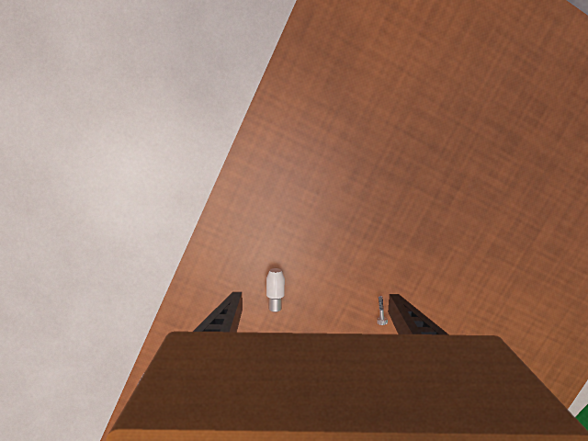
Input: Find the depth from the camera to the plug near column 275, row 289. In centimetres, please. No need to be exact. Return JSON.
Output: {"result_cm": 31}
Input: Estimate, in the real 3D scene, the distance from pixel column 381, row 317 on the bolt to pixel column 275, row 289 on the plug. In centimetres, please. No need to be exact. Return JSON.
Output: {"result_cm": 10}
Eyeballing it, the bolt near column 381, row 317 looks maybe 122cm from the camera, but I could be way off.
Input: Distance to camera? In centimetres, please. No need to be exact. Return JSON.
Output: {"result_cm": 34}
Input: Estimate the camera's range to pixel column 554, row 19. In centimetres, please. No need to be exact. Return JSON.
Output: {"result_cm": 31}
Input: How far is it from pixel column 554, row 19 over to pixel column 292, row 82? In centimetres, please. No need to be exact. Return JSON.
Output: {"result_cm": 22}
